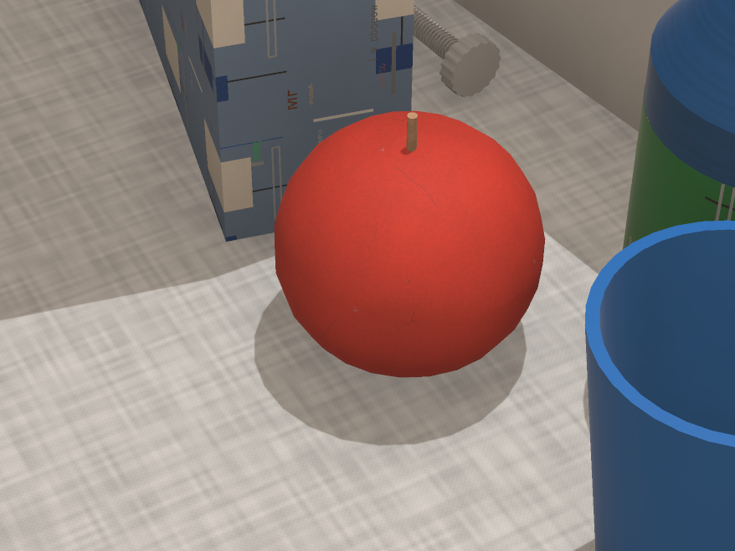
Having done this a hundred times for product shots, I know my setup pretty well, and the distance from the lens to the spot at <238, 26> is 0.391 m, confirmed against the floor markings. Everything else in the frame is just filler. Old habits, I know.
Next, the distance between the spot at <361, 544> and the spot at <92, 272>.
0.099 m.
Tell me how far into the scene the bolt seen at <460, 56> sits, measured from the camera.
0.461 m.
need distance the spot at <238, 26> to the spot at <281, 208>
0.04 m.
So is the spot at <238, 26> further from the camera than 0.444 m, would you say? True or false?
False.
